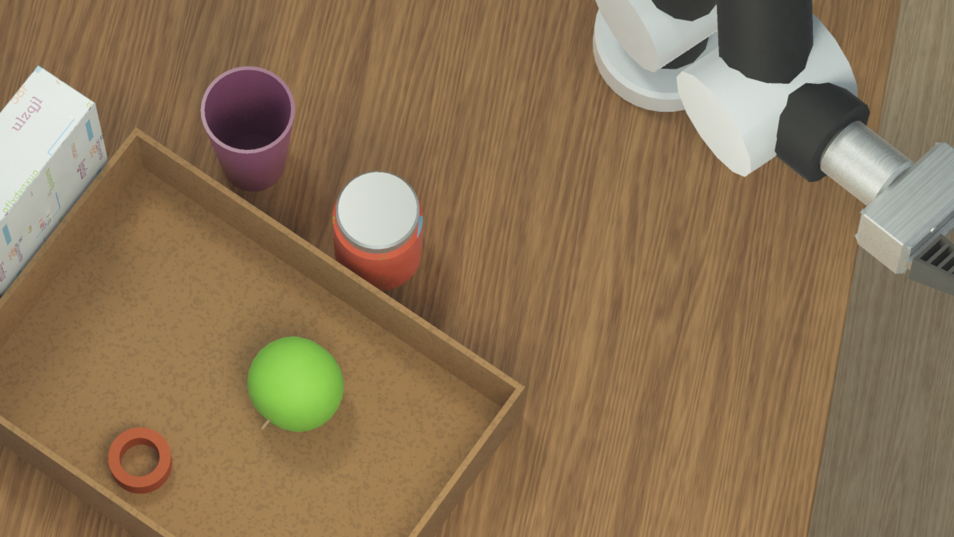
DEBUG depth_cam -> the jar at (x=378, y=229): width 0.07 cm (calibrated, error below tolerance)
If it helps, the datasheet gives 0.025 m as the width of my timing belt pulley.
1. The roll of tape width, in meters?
I'd estimate 0.05 m.
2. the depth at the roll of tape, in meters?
I'd say 2.75 m.
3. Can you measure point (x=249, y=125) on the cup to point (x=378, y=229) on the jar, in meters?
Roughly 0.18 m.
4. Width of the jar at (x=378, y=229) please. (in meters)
0.07 cm can't be right. It looks like about 0.07 m.
